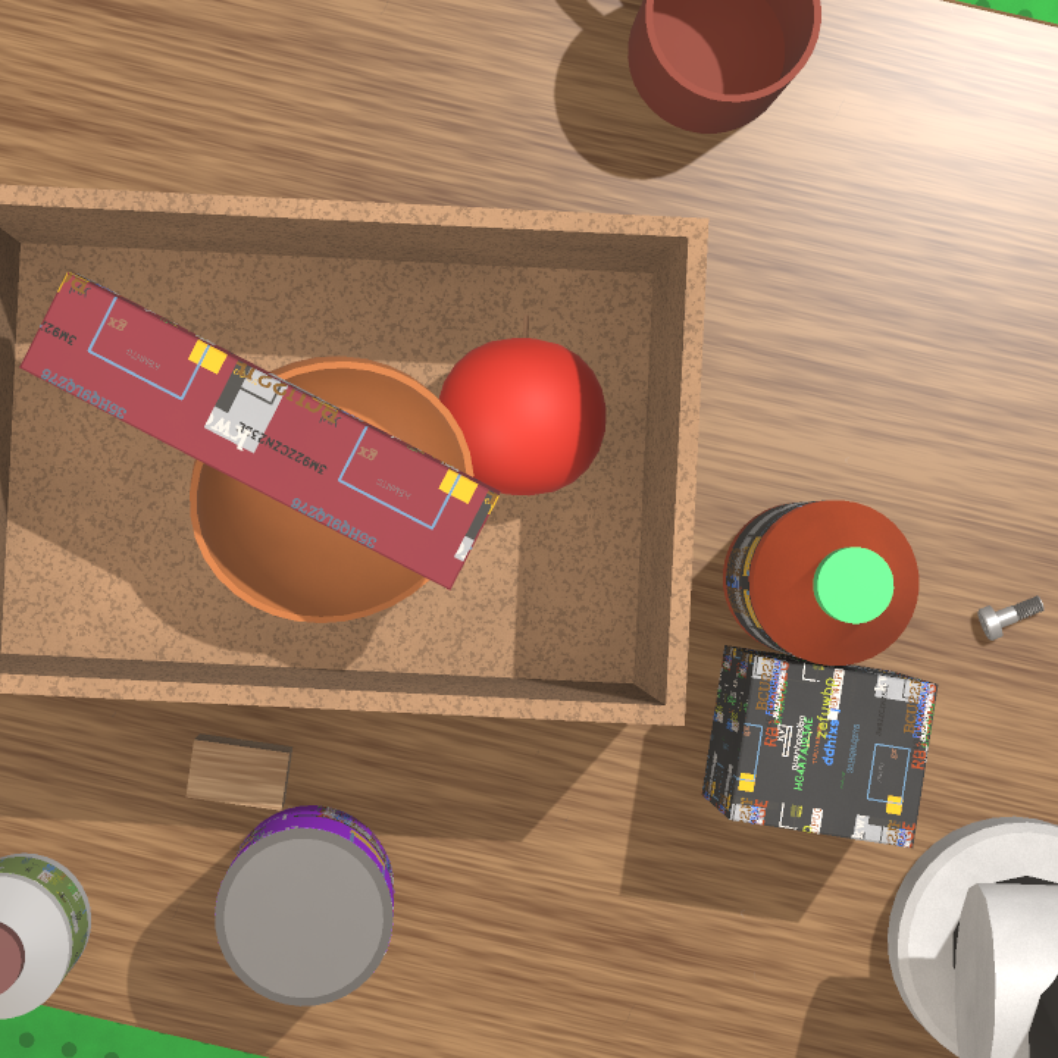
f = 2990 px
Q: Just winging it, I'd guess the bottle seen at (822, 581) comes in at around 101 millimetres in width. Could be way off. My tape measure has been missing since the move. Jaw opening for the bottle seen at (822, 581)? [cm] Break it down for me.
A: Distance ≈ 121.8 cm
Edge pixels: (821, 501), (821, 663)
Size in the image = 663 - 501 = 162 px
Real size = distance * size in the image / focal length = 121.8 * 162 / 2990 = 6.6 cm
